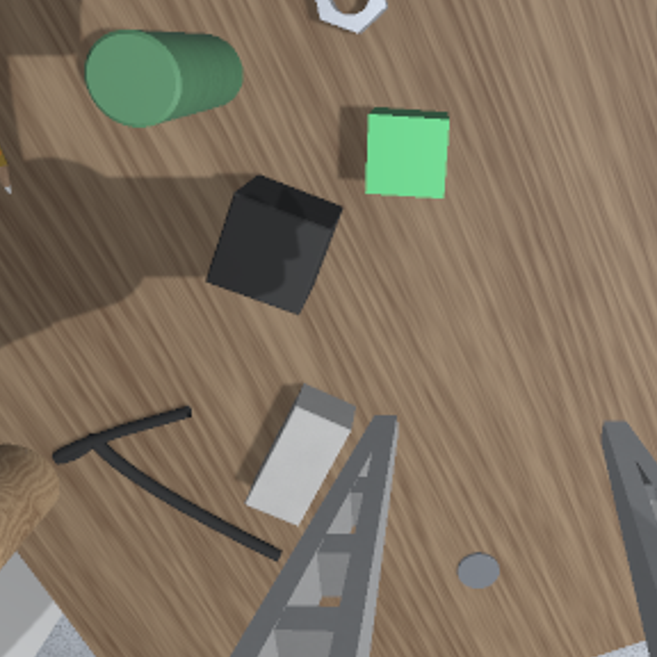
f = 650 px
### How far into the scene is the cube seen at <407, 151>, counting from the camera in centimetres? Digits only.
24

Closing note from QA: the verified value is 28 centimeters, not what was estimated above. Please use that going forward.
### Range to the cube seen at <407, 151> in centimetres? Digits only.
28

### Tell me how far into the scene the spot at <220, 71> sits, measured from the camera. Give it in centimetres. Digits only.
27.8

